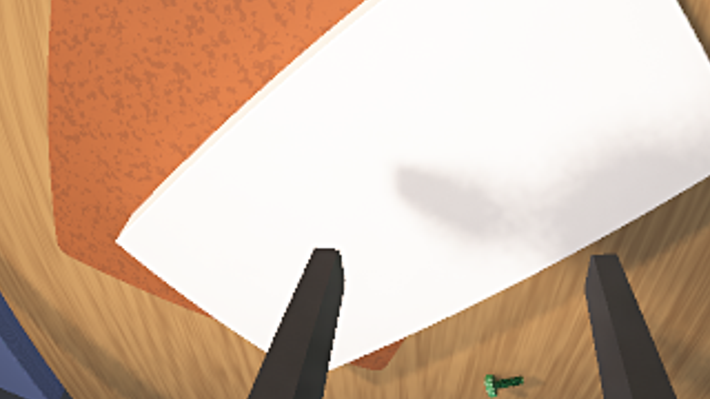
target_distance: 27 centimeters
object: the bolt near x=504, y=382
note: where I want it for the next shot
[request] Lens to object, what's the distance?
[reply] 30.7 centimeters
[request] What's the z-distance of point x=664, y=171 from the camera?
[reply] 17.9 centimeters
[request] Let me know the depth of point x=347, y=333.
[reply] 26.7 centimeters
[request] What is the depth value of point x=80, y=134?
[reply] 24.3 centimeters
